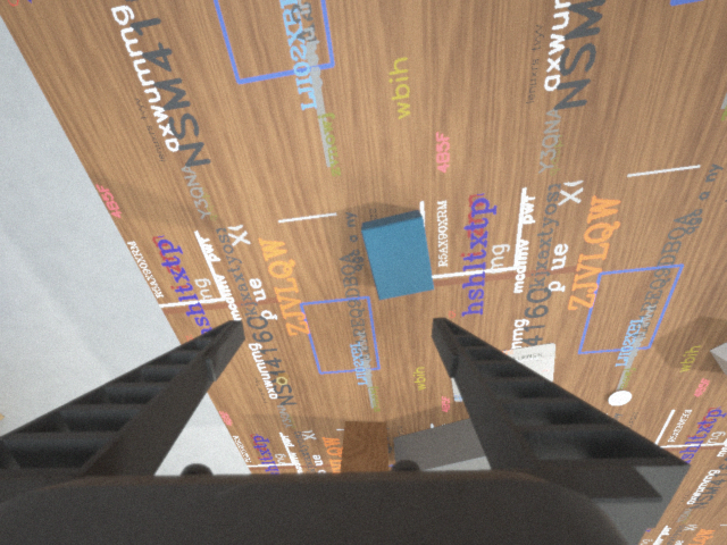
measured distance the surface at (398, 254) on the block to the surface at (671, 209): 17.7 centimeters
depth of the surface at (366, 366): 24 centimeters
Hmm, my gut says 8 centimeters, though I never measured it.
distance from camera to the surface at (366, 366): 24 centimeters
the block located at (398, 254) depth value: 17.2 centimeters
